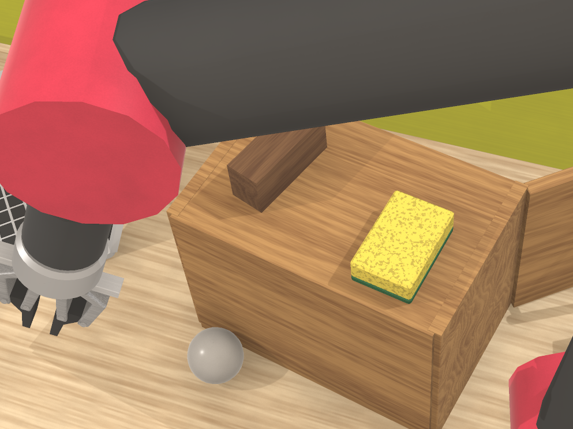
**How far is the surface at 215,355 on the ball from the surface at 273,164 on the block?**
Somewhere around 0.219 m.

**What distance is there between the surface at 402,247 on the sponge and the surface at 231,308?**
It's about 0.226 m.

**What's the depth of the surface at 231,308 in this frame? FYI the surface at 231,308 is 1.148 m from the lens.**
The depth is 1.148 m.

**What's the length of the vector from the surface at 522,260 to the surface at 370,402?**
0.213 m

